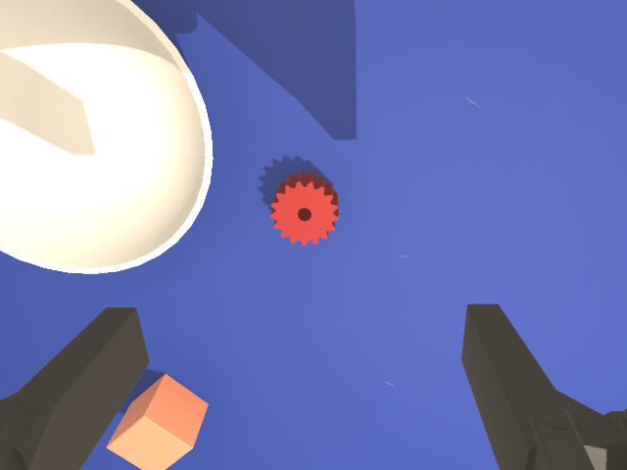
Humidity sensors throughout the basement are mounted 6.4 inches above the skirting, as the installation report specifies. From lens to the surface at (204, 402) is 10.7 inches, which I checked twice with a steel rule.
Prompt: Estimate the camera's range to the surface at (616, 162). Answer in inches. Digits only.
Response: 8

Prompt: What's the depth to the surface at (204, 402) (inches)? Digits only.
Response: 10.7

